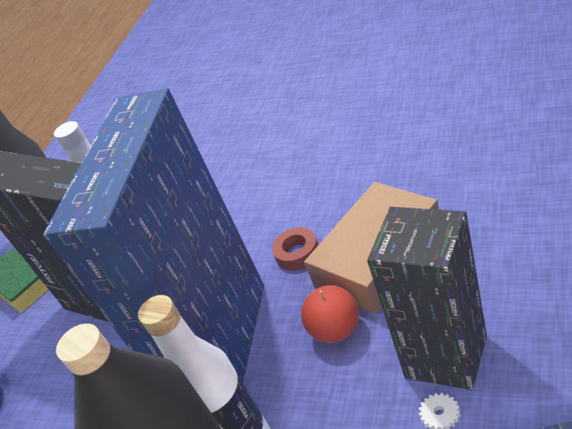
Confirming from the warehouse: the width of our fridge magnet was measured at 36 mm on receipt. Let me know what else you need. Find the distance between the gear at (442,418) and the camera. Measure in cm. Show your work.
Actual size ~ 3.9 cm
Edges: (421, 419), (458, 405)
Size in pixels = sqrt((458 - 421)**2 + (419 - 405)**2) = 40 px
Focal length ~ 710 px
Depth = focal length * actual size / size in pixels = 710 * 3.9 / 40 = 69.2 cm
